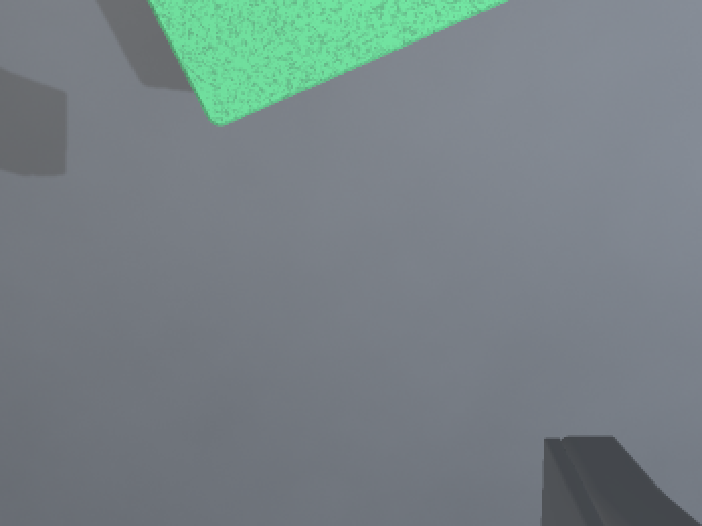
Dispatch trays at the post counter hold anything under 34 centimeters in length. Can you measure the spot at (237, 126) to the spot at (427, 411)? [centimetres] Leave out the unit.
11.4
